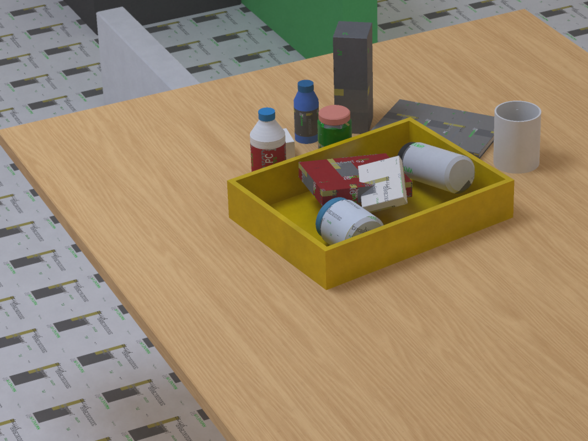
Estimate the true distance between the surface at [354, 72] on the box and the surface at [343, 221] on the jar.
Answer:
47 cm.
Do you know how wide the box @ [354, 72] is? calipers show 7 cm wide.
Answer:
7 cm.
